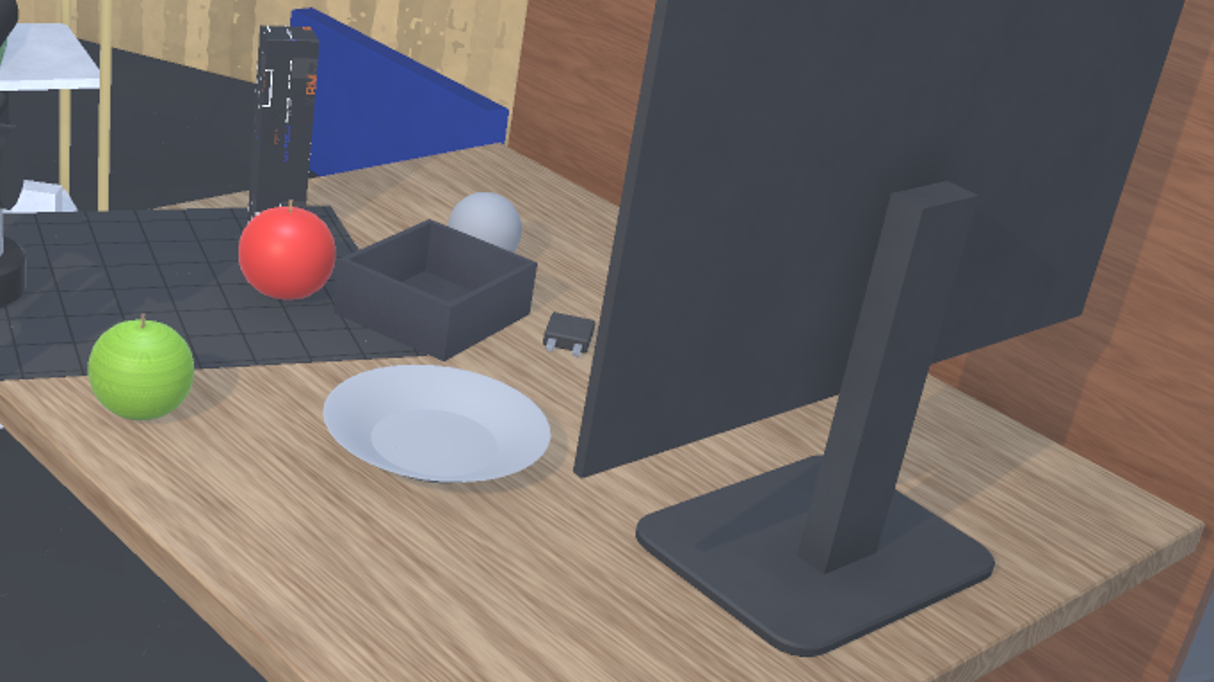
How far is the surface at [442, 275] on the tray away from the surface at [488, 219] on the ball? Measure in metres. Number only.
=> 0.06
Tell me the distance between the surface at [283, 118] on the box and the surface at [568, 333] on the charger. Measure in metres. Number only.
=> 0.31
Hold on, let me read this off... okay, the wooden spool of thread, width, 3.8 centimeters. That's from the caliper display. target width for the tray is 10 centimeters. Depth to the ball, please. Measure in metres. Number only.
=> 1.5
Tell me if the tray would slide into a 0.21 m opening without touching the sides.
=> yep
